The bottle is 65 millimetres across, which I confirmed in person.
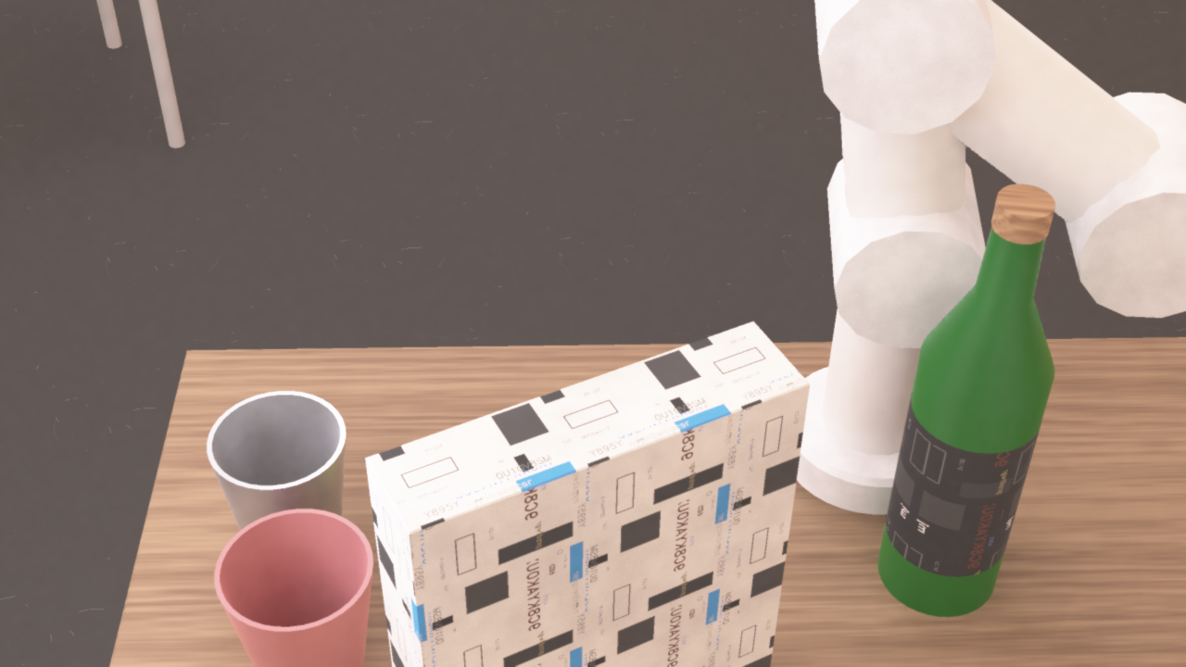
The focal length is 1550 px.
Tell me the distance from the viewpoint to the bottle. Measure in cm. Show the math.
Actual size ≈ 6.5 cm (as stated)
Opposite edges: (914, 381), (1042, 417)
Size in the image = √((1042 - 914)² + (417 - 381)²) = 133 px
Distance = focal length × actual size / size in the image = 1550 × 6.5 / 133 = 75.8 cm
